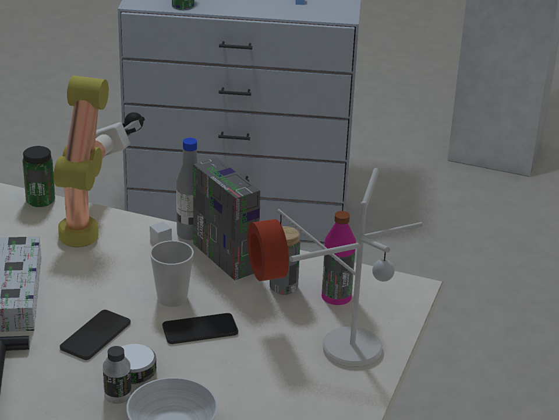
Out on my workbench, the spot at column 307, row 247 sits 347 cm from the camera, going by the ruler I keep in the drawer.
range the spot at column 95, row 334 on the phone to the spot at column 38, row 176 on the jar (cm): 41
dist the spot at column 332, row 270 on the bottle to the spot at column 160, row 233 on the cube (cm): 33
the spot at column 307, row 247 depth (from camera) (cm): 347
